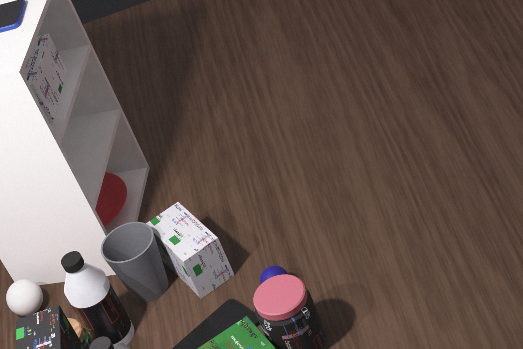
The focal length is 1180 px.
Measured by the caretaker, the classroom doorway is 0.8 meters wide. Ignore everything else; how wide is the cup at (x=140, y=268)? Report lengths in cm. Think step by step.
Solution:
Distance from the camera ~ 173.7 cm
Endpoints: (118, 277), (157, 247)
Span in the image = sqrt((157 - 118)**2 + (277 - 247)**2) = 49 px
Real span = distance from the camera * span in the image / focal length = 173.7 * 49 / 1180 = 7.2 cm
